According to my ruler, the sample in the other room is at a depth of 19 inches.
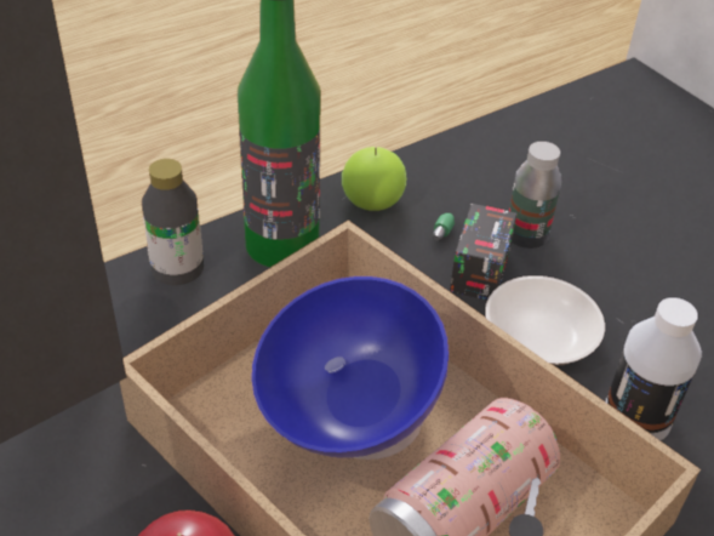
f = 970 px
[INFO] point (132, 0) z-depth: 107.7 inches
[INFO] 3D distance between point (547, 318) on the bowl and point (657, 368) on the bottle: 6.8 inches
